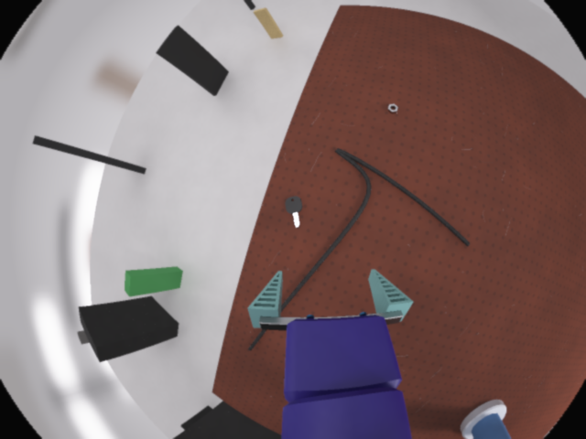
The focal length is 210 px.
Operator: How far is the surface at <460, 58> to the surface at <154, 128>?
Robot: 2809 millimetres
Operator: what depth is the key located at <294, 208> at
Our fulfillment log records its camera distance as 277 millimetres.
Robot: 277 millimetres
